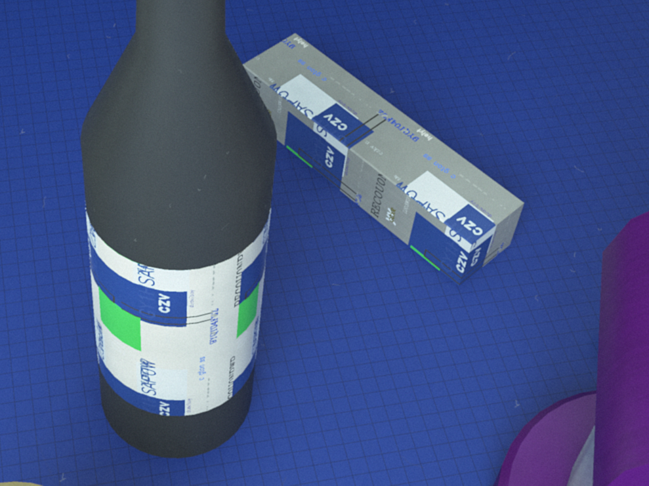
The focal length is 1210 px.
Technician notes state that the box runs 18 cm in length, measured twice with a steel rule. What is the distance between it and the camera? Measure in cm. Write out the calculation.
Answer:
Physical span = 18.0 cm (given)
Opposite edges: (257, 56), (500, 251)
Apparent span = √((500 − 257)² + (251 − 56)²) = 312 px
Depth = focal length × physical span / apparent span = 1210 × 18.0 / 312 = 69.8 cm
